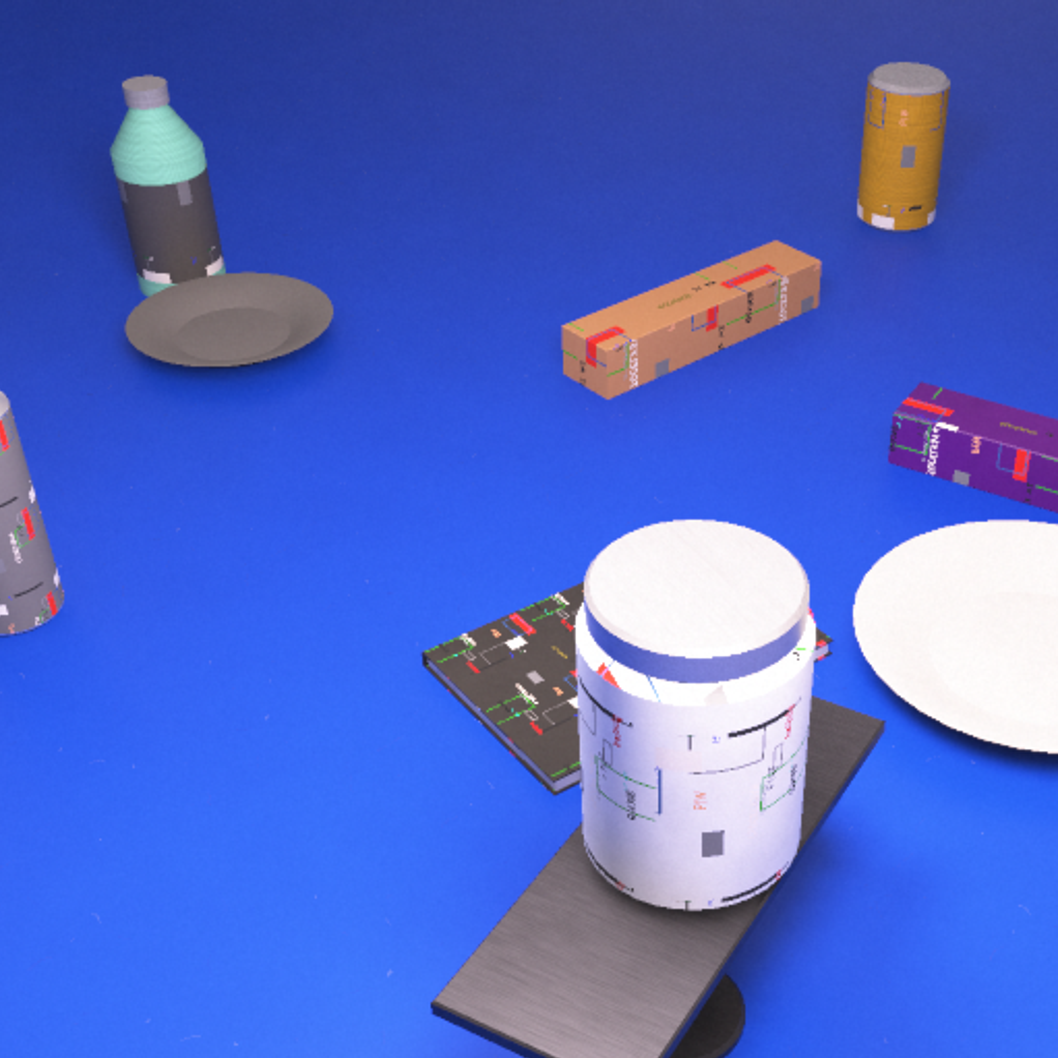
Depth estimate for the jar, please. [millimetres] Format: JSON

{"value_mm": 529}

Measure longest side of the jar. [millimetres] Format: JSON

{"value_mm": 143}

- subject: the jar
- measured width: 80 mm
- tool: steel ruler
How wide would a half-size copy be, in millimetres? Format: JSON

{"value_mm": 40}

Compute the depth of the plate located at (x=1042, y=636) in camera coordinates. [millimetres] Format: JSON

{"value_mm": 894}

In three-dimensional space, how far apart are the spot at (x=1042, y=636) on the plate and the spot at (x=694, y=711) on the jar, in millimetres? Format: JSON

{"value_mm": 414}

